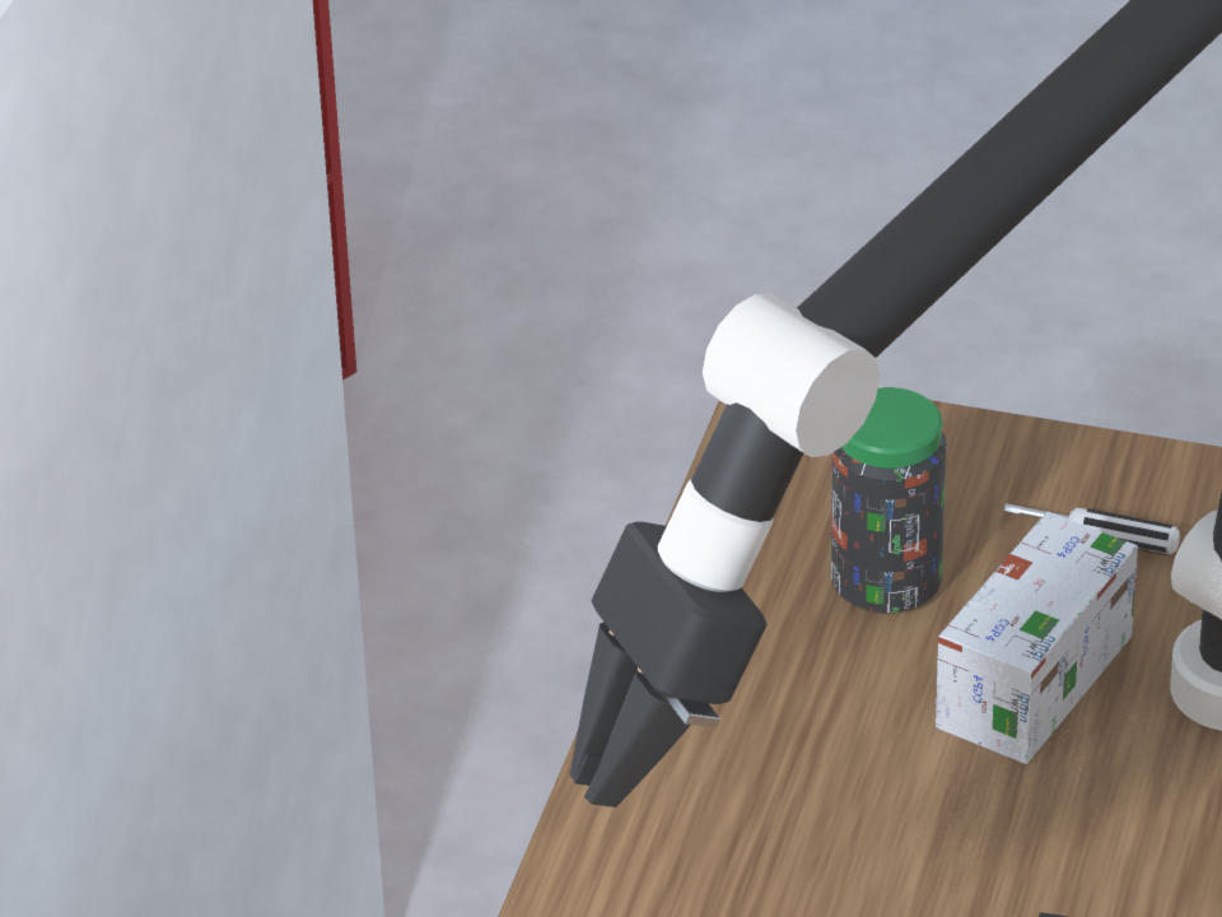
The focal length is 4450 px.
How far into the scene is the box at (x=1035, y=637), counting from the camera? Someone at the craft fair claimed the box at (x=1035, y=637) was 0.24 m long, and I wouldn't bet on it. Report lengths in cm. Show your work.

Real size ≈ 15.5 cm
Opposite edges: (955, 734), (1115, 538)
Size in pixels = √((1115 − 955)² + (734 − 538)²) = 253 px
Depth = focal length × real size / size in pixels = 4450 × 15.5 / 253 = 272.6 cm
